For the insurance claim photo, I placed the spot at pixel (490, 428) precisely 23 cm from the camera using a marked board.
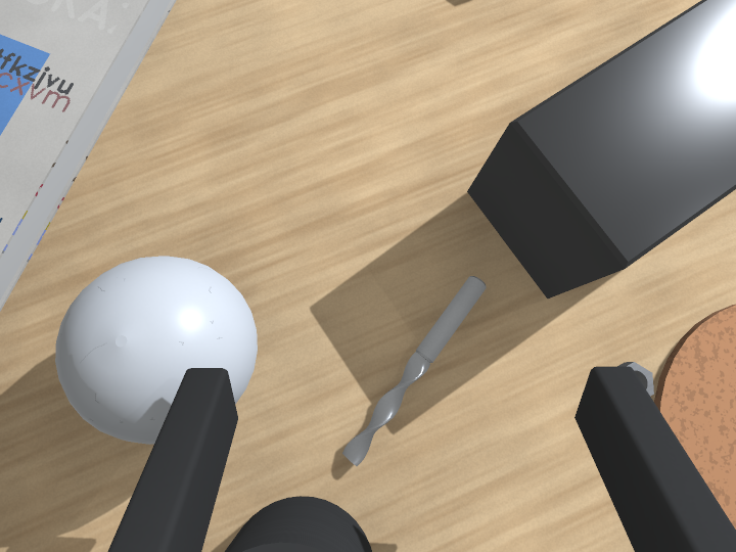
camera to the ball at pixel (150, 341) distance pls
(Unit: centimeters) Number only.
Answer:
16.2
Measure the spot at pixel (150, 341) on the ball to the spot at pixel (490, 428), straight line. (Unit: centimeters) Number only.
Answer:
15.5
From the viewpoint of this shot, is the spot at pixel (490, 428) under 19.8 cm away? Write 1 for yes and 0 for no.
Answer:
0
